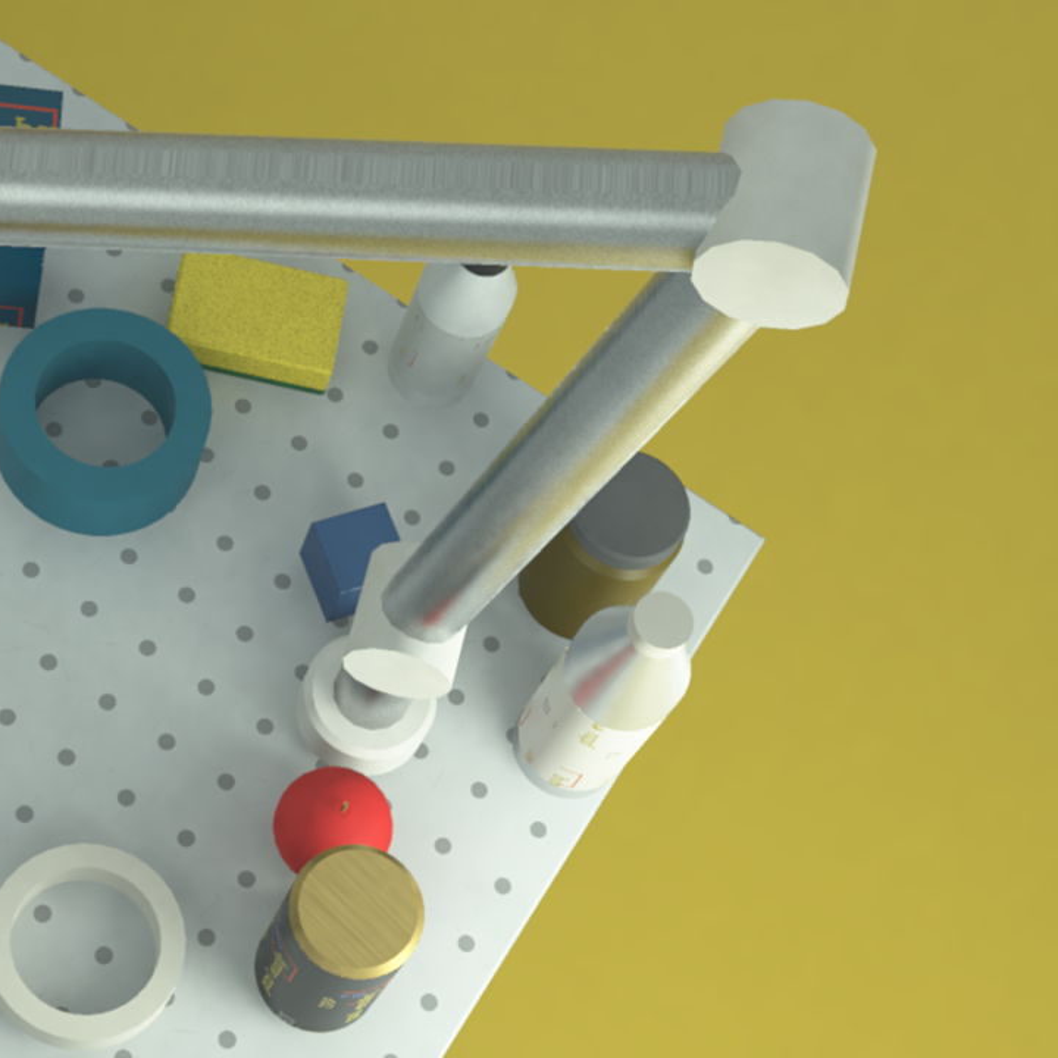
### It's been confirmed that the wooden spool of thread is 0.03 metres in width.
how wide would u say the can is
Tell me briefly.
0.06 metres or so.

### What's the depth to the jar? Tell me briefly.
About 1.37 metres from the camera.

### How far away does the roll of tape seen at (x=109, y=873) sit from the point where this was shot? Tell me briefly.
Roughly 1.35 metres.

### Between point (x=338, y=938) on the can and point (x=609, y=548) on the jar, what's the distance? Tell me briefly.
approx 0.26 metres

